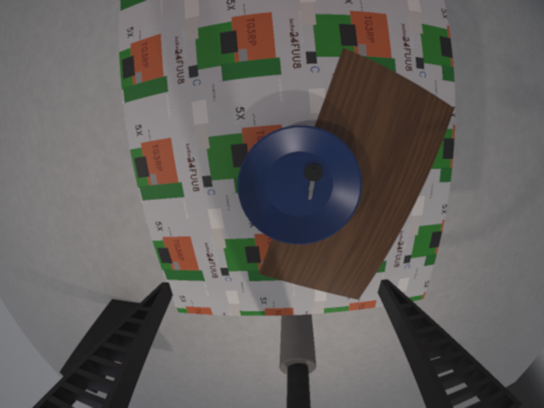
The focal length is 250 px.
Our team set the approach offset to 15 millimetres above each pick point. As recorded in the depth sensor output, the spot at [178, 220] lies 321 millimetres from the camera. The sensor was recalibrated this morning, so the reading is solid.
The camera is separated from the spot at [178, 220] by 321 millimetres.
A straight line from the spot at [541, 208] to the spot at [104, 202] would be 2446 millimetres long.
